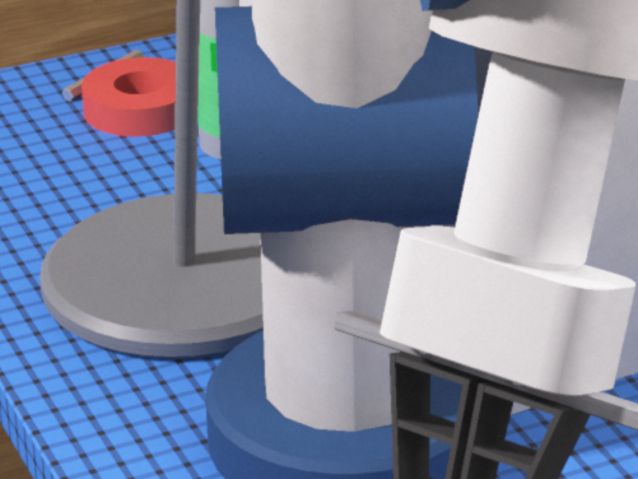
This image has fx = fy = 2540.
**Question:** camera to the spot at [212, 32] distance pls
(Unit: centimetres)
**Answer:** 150.1 cm

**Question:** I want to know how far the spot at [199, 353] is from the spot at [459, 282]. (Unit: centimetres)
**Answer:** 58 cm

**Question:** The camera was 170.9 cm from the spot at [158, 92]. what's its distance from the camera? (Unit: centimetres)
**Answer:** 170.9 cm

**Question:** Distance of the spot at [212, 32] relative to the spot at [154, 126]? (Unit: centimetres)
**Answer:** 10.1 cm

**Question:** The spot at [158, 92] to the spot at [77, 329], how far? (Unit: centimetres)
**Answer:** 28 cm

